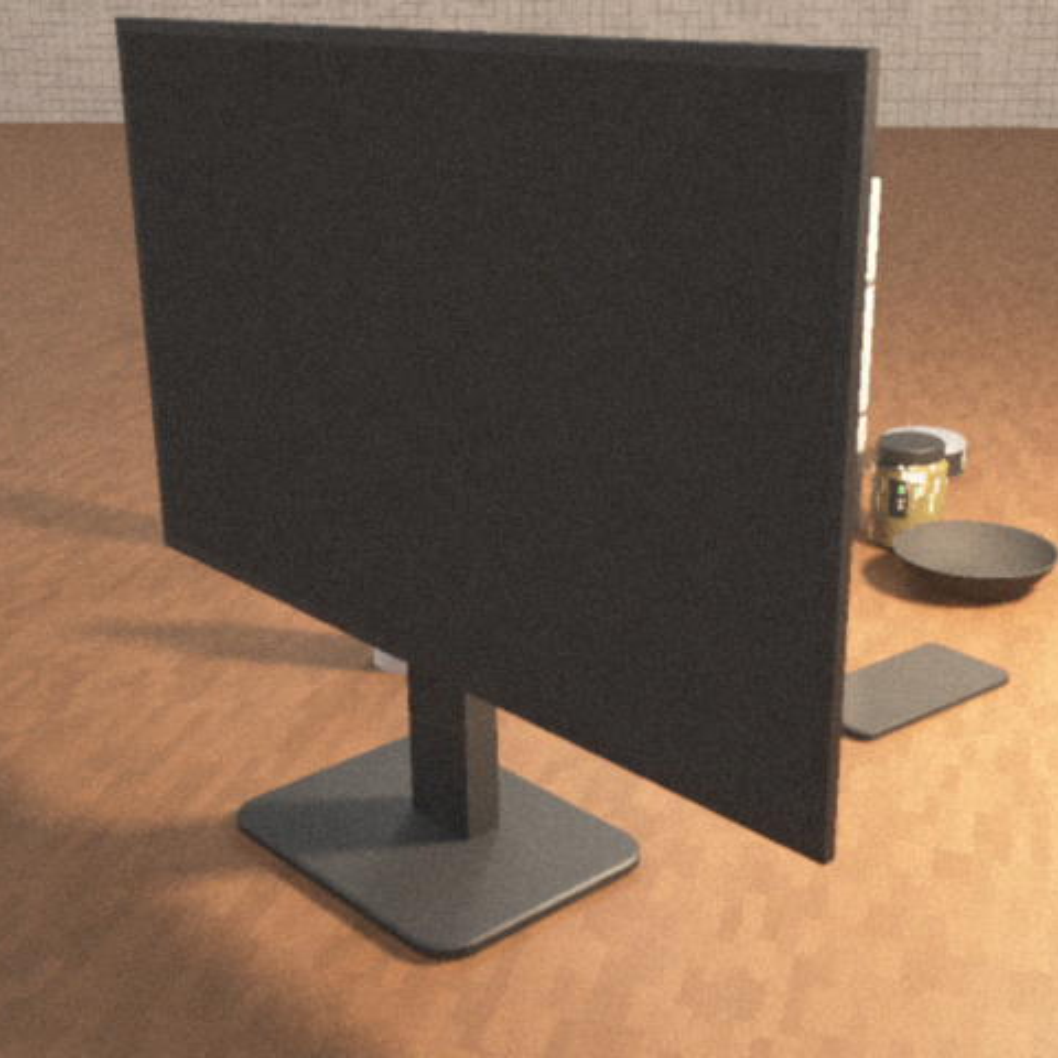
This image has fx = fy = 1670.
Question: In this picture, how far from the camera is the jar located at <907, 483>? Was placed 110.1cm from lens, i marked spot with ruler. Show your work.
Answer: Distance ≈ 110.1 cm (your figure)
So the depth is 110.1 cm.
